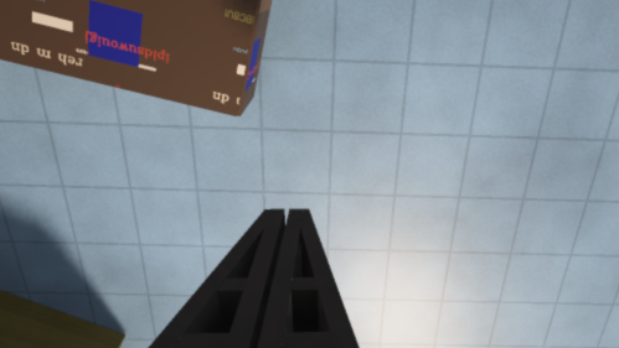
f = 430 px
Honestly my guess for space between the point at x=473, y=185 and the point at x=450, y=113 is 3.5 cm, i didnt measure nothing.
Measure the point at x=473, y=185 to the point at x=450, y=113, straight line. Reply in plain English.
I get 3.2 cm.
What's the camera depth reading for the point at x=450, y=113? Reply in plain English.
The camera is 15.9 cm from the point at x=450, y=113.
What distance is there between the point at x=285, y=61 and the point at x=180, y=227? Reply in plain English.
They're about 8.3 cm apart.
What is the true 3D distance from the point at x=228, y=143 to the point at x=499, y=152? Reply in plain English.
Close to 10.5 cm.
